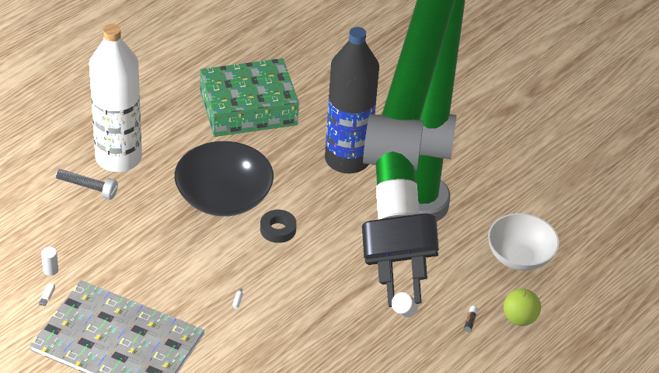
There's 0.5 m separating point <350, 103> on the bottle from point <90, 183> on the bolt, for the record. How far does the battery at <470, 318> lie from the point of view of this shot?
The depth is 2.97 m.
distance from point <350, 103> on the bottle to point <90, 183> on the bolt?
0.5 m
